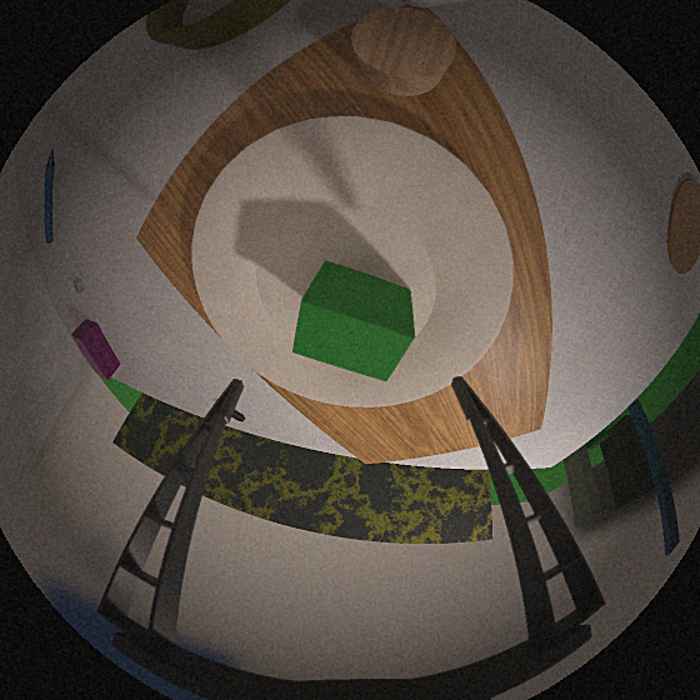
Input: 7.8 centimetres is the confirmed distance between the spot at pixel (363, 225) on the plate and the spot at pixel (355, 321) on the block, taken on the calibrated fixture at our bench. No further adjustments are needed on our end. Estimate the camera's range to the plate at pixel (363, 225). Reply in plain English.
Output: The camera is separated from the plate at pixel (363, 225) by 16.6 centimetres.
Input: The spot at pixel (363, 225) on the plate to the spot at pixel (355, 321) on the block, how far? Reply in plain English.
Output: The Euclidean distance from the spot at pixel (363, 225) on the plate to the spot at pixel (355, 321) on the block measures 7.8 centimetres.
